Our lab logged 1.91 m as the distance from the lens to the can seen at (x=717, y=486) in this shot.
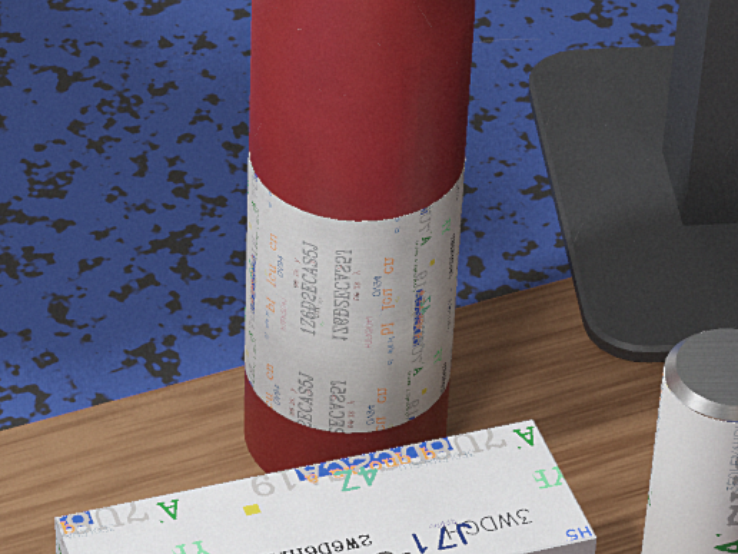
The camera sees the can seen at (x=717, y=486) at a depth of 1.91 m.
